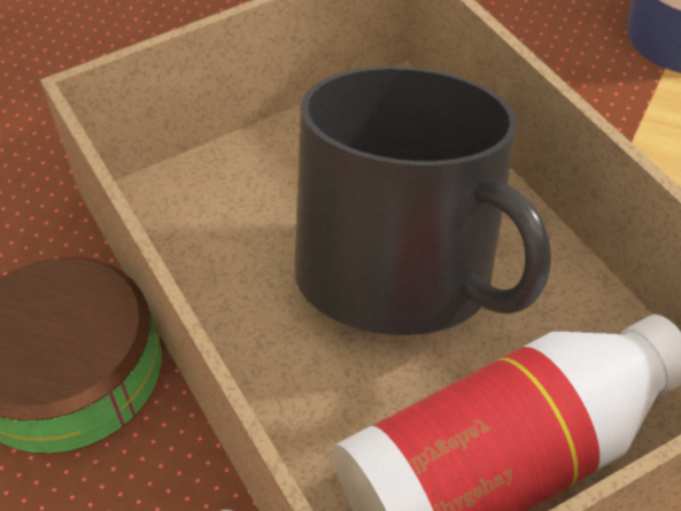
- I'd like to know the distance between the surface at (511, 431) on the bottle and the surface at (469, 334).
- 9.7 cm
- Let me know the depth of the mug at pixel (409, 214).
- 41.5 cm
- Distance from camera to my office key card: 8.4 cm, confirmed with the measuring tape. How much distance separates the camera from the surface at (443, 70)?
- 56.5 cm
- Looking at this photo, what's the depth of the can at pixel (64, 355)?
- 44.2 cm
